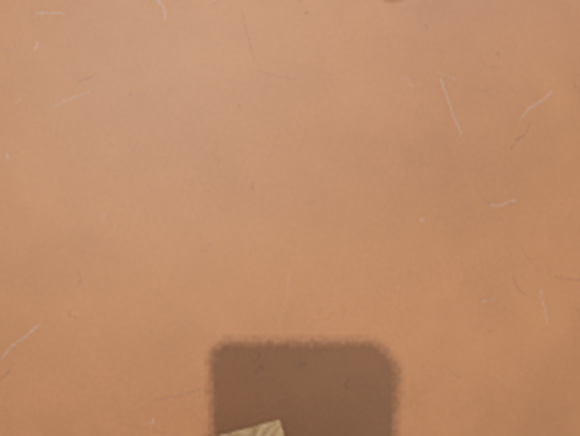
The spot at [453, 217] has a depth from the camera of 16 centimetres.
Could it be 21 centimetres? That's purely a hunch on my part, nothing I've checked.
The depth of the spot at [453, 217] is 16 centimetres.
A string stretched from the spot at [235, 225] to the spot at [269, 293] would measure 2 centimetres.
